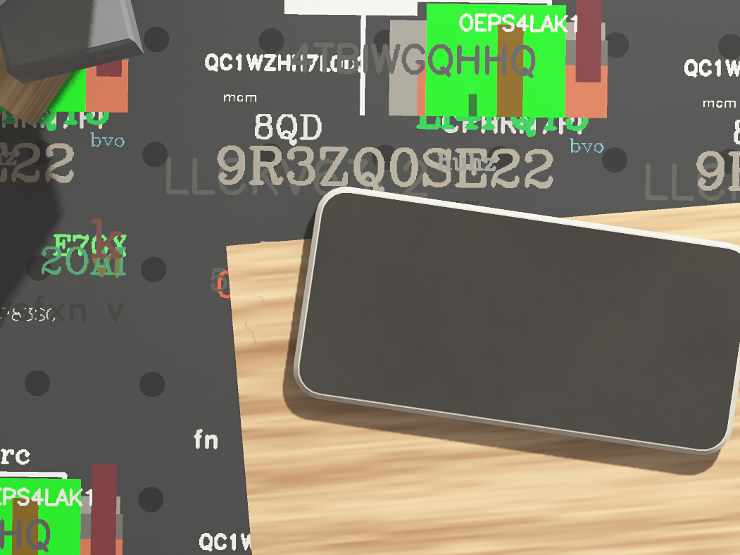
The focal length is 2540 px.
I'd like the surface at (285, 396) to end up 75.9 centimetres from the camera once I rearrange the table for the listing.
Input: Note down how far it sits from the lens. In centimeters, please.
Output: 84.9
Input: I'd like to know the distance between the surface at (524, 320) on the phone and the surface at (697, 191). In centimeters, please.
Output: 7.3
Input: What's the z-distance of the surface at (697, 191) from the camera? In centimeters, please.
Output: 85.2
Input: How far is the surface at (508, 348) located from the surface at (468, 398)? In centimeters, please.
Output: 2.1
